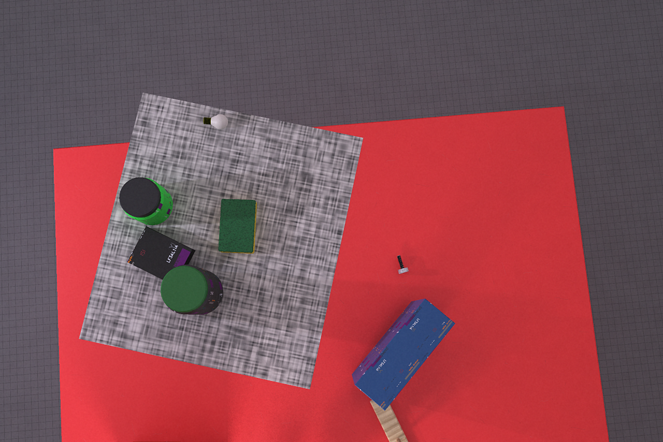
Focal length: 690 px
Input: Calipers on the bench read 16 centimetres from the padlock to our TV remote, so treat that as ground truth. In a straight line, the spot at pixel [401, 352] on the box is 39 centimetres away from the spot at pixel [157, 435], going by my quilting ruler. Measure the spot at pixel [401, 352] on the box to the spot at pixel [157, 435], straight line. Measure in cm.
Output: 39 centimetres.
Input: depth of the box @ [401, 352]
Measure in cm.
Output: 84 centimetres.
